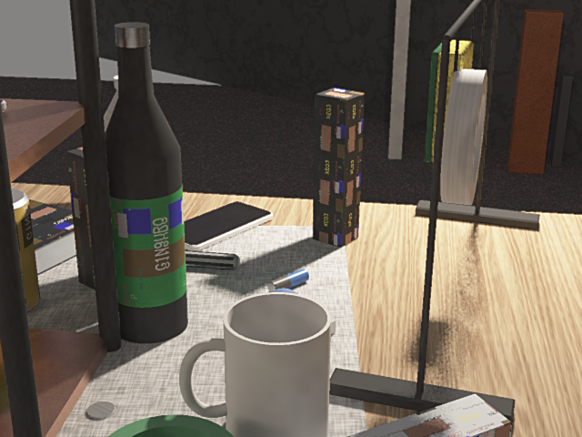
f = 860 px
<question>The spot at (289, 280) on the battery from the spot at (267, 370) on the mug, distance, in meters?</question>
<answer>0.302m</answer>
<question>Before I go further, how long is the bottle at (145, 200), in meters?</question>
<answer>0.304m</answer>
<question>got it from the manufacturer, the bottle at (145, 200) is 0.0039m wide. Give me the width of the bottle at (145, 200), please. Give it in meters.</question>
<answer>It looks closer to 0.066m, so I'd double-check that 0.0039m.</answer>
